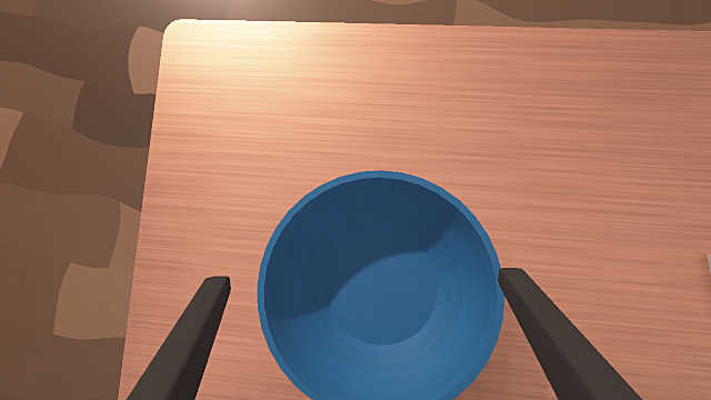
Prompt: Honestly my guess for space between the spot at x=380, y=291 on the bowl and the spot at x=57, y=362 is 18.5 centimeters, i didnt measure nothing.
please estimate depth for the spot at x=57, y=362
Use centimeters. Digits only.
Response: 23

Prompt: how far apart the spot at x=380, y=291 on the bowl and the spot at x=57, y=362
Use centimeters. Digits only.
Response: 16.6

